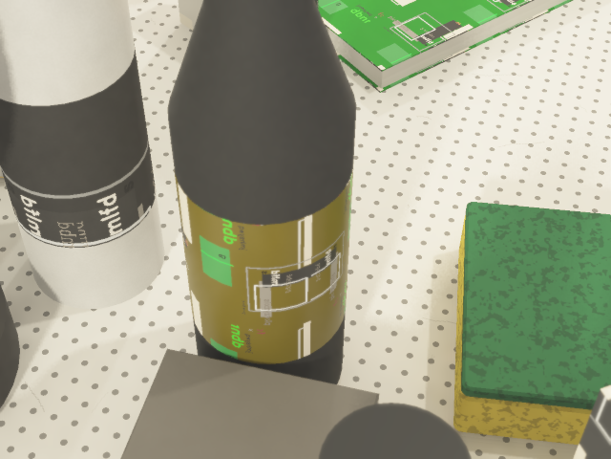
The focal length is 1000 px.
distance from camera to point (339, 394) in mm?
roughly 356 millimeters
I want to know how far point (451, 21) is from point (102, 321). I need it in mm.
roughly 261 millimeters
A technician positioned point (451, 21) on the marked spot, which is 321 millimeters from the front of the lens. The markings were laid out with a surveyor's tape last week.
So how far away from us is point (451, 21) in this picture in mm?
321 millimeters
